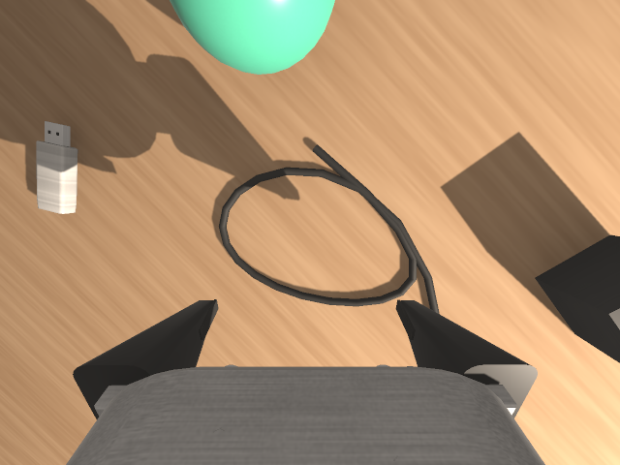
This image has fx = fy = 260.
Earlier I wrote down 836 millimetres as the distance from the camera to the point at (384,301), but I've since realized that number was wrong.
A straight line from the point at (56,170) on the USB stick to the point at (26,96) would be 52 millimetres long.
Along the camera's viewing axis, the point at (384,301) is 147 millimetres out.
